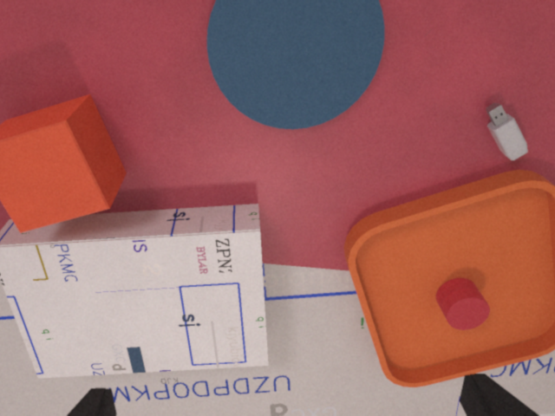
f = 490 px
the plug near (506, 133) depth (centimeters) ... 31.8
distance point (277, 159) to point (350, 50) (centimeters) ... 8.2
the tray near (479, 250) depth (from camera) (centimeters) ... 37.3
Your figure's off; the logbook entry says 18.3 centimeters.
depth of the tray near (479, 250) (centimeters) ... 18.3
